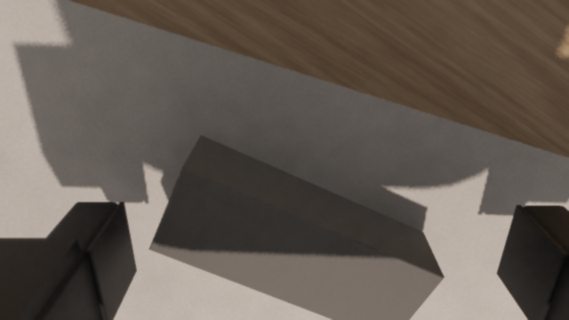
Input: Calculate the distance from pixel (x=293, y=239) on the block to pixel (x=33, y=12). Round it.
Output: ~0.09 m.
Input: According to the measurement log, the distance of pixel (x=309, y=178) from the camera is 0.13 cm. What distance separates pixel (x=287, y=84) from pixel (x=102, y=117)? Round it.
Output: ~0.06 m.
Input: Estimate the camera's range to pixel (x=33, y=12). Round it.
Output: ~0.11 m.
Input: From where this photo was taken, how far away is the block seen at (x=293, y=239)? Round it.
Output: ~0.11 m.
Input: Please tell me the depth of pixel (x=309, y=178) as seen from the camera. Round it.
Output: It looks closer to 0.13 m, so I'd double-check that 0.13 cm.
